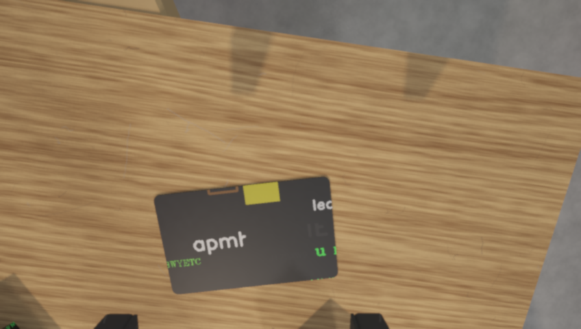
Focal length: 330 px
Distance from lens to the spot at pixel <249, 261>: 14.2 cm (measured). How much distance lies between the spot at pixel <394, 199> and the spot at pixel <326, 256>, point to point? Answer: It comes to 3.7 cm.
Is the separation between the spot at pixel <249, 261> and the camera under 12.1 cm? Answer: No.
